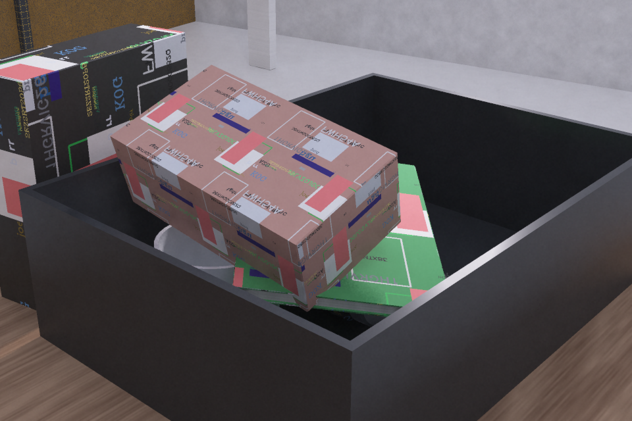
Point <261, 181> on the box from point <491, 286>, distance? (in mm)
155
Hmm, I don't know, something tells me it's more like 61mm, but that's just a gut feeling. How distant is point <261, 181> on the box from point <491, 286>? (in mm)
155
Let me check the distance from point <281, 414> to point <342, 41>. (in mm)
3650
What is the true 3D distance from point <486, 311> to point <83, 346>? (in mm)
283
